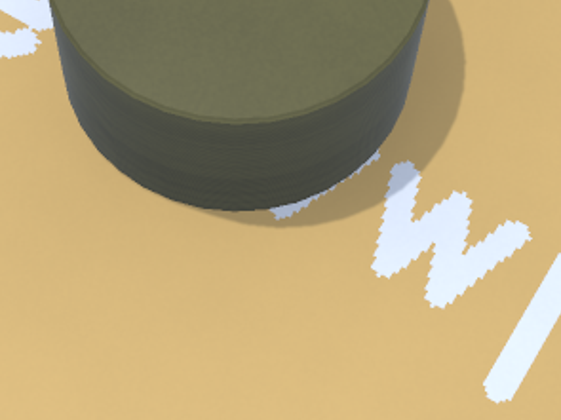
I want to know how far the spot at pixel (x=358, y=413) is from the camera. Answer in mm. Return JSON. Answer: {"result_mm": 249}
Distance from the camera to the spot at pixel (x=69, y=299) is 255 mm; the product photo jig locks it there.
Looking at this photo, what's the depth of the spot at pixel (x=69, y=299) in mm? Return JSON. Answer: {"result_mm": 255}
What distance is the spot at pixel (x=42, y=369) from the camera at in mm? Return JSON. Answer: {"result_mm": 251}
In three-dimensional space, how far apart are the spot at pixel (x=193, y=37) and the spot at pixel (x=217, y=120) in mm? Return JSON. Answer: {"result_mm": 14}
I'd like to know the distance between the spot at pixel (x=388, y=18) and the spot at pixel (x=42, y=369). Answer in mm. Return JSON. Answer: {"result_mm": 74}
